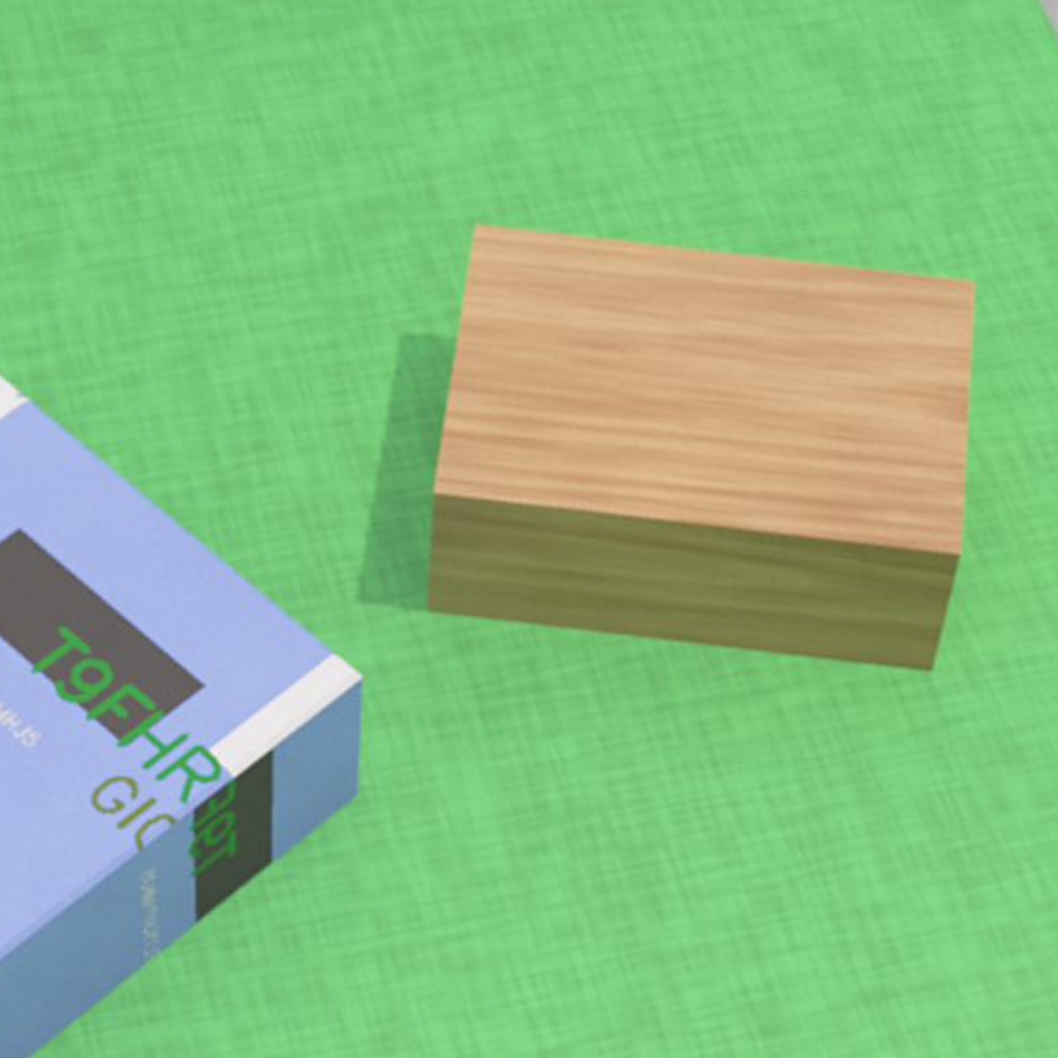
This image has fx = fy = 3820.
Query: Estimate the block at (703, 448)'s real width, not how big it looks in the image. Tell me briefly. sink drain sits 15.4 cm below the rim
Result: Looks like 7.2 cm.
